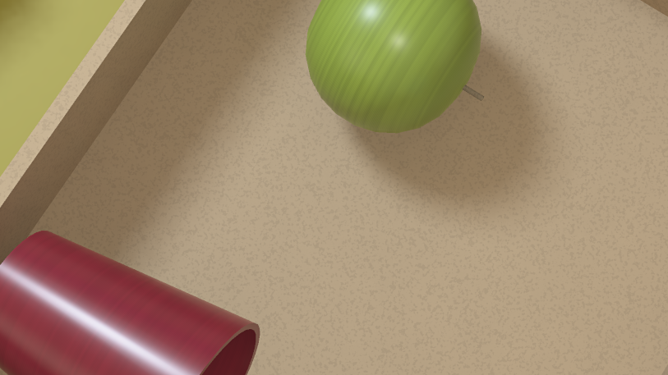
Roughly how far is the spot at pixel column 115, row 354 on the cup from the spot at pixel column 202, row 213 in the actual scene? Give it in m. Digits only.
0.132
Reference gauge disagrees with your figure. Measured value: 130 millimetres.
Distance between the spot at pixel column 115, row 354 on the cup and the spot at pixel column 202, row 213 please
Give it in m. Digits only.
0.13
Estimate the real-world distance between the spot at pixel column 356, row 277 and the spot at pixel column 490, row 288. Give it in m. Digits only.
0.062
